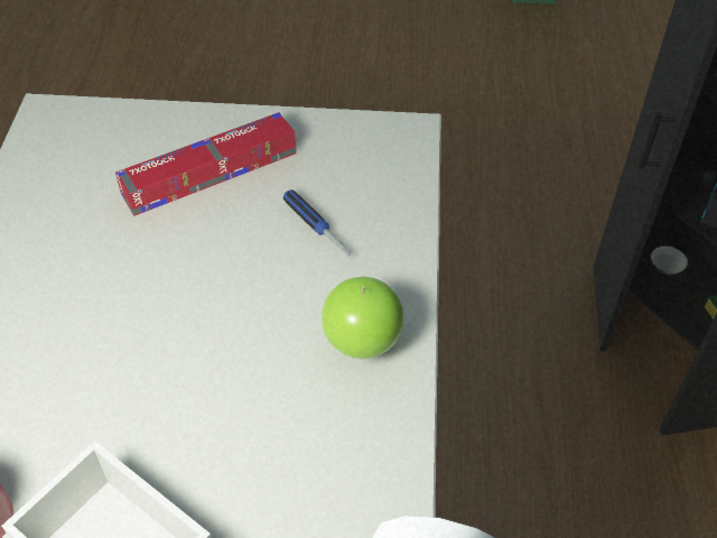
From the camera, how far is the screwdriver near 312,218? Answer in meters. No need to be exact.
1.05 m
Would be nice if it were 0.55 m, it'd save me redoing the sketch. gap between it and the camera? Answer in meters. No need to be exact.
1.05 m
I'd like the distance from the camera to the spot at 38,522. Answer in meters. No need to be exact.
0.79 m
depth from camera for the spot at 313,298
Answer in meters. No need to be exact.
1 m
